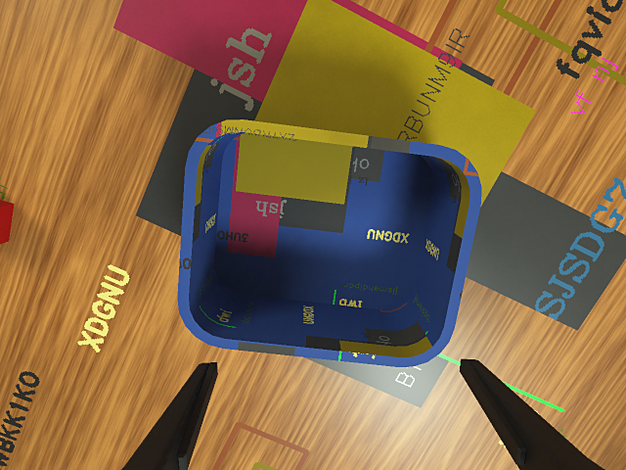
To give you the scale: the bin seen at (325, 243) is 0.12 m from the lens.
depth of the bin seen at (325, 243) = 0.12 m
